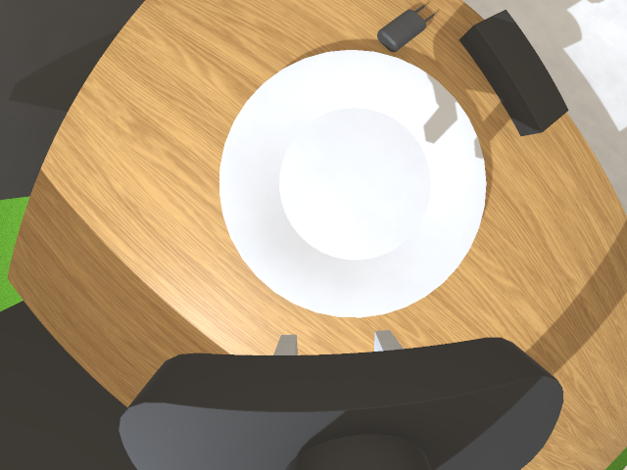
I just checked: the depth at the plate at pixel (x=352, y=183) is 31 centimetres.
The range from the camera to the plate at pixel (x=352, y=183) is 31 centimetres.
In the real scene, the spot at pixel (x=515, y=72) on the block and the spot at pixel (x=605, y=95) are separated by 53.1 centimetres, point to point.
